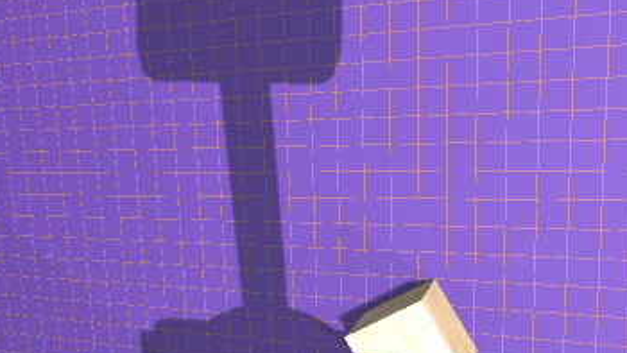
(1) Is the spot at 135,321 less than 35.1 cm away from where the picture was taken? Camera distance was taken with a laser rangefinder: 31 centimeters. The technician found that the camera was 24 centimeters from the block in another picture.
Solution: Yep
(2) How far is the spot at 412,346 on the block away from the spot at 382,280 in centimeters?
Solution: 3.8 cm
